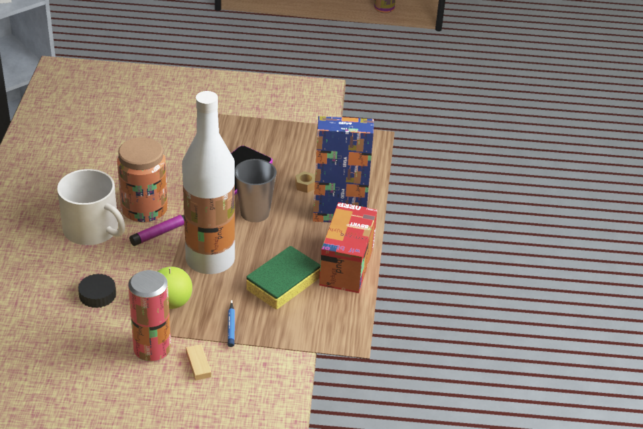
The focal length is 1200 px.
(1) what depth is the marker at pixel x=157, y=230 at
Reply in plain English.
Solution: The distance between the lens and the marker at pixel x=157, y=230 is 189 centimetres.
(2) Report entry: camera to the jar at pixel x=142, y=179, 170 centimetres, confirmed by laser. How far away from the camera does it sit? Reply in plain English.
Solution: The distance between the lens and the jar at pixel x=142, y=179 is 170 centimetres.
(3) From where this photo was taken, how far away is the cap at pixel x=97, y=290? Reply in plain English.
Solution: Along the camera's viewing axis, the cap at pixel x=97, y=290 is 162 centimetres out.
